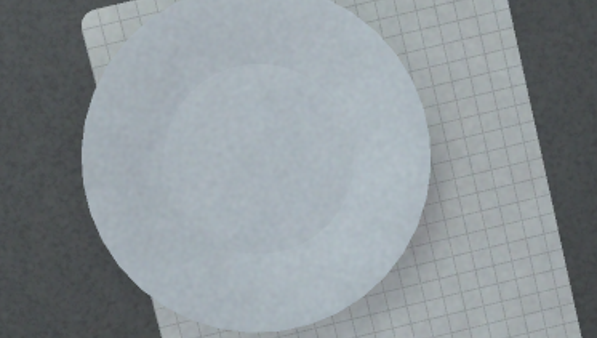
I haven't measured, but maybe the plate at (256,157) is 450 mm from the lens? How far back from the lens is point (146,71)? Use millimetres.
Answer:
414 mm
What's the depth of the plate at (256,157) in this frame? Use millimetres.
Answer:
428 mm
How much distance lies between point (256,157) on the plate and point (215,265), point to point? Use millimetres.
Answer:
73 mm
